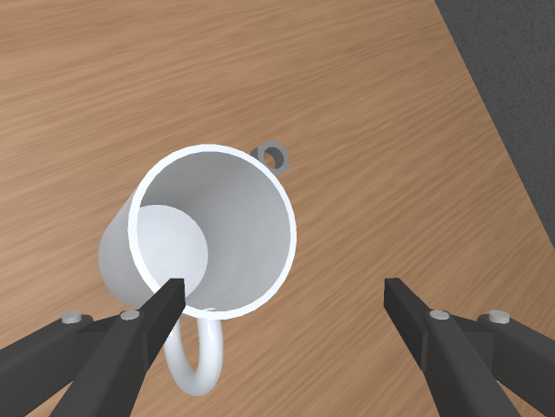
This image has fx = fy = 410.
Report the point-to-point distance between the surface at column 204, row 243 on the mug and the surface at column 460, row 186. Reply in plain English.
Measured in 3D, the distance from the surface at column 204, row 243 on the mug to the surface at column 460, row 186 is 11 inches.

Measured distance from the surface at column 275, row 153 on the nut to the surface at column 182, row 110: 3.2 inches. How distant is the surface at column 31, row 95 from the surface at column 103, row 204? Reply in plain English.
The segment joining the surface at column 103, row 204 and the surface at column 31, row 95 has a length of 3.3 inches.

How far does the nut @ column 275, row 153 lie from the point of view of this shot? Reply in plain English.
The camera is separated from the nut @ column 275, row 153 by 13.4 inches.

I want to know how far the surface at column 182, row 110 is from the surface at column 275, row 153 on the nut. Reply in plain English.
The Euclidean distance from the surface at column 275, row 153 on the nut to the surface at column 182, row 110 measures 3.2 inches.

